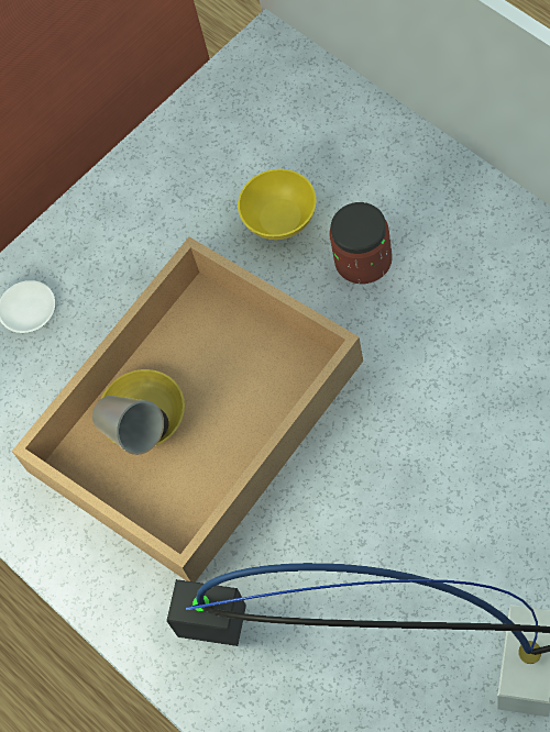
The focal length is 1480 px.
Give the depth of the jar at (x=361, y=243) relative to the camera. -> 207 centimeters
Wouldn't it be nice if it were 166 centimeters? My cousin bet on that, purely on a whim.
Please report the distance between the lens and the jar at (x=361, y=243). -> 207 centimeters
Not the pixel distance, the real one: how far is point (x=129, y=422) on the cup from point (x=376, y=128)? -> 61 centimeters
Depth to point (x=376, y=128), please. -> 227 centimeters
